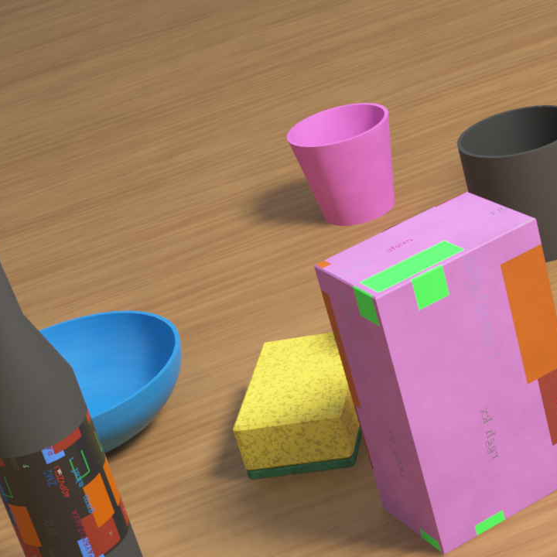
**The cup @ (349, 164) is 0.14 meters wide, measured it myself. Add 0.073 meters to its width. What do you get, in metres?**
0.213

